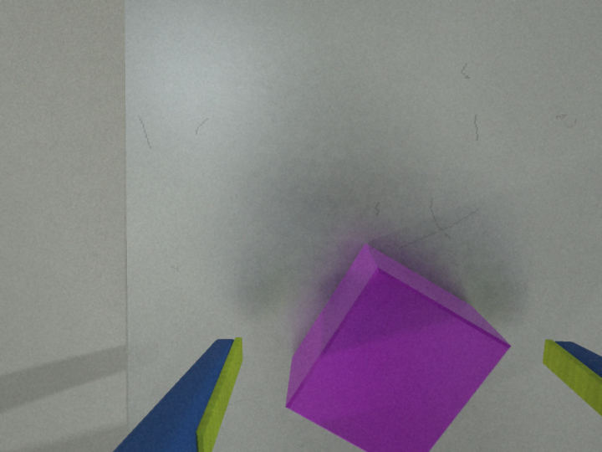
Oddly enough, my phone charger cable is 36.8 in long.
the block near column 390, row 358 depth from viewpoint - 3.9 in
